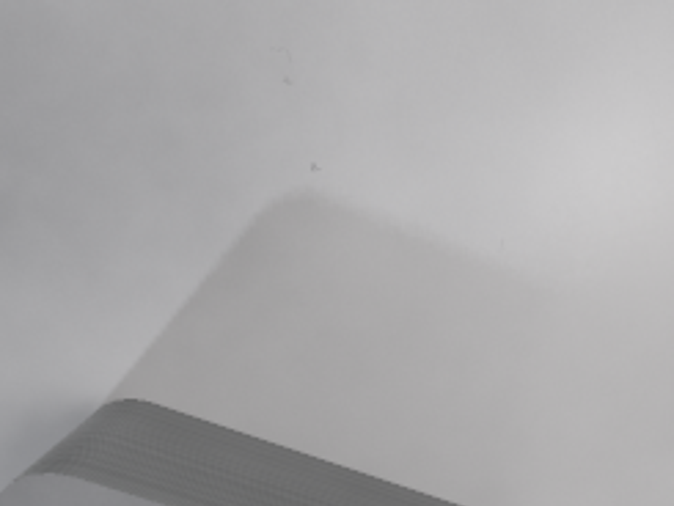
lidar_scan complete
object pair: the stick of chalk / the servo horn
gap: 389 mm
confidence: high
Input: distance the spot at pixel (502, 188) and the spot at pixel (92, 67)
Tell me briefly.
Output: 84 mm or so.
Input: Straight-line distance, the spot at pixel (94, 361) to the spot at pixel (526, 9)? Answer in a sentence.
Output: They're about 116 mm apart.
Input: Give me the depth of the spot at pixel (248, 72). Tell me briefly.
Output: Close to 112 mm.
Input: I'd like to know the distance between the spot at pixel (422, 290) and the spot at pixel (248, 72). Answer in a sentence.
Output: They're about 55 mm apart.
